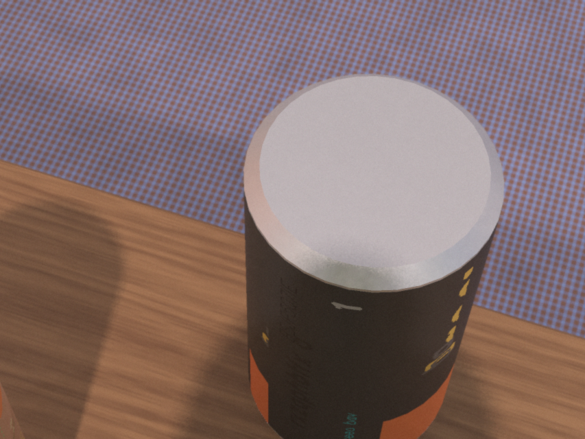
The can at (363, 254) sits 29 centimetres from the camera.
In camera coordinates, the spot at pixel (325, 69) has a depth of 158 centimetres.
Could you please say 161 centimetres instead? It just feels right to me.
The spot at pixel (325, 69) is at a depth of 158 centimetres.
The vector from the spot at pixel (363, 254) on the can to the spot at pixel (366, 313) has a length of 2 centimetres.
